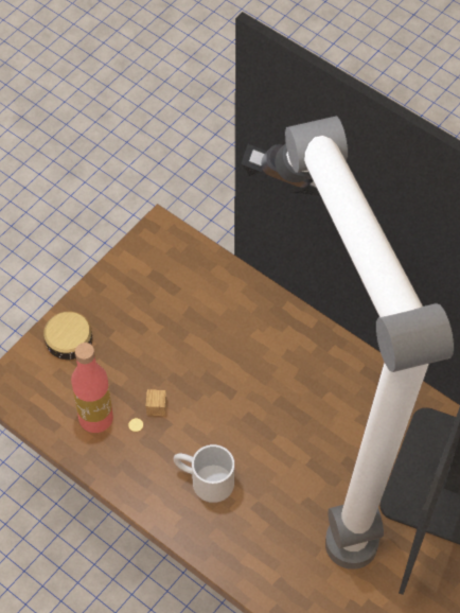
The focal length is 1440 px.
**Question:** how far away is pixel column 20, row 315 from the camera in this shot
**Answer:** 345 cm

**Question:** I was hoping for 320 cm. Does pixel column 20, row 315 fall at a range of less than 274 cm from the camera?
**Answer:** Nope

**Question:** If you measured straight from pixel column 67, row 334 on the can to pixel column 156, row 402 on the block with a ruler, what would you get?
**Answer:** 21 cm

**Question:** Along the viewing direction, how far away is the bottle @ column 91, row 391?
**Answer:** 236 cm

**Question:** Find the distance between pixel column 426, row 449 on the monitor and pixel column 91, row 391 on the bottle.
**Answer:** 58 cm

